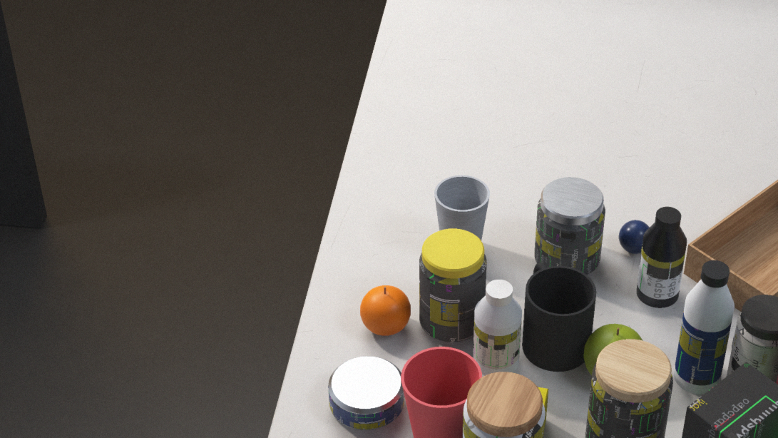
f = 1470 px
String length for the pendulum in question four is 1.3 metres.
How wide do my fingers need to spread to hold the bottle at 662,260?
0.05 metres
